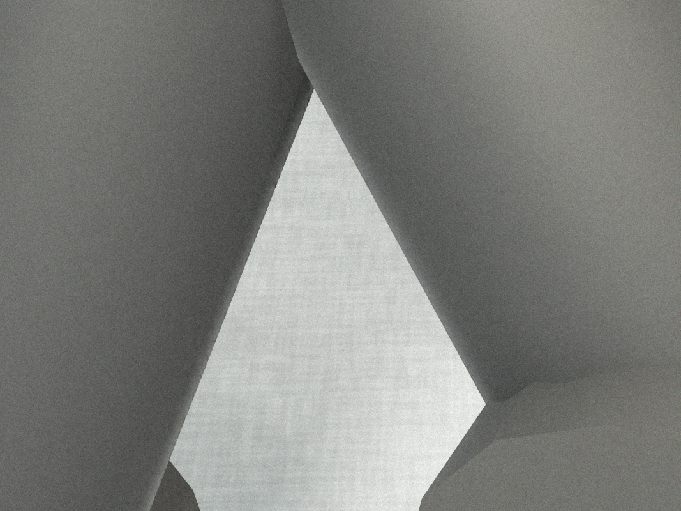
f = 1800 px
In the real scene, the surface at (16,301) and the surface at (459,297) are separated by 8cm, point to point.
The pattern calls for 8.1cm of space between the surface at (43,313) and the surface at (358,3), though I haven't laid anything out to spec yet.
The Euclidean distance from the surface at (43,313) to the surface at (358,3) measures 8.5cm.
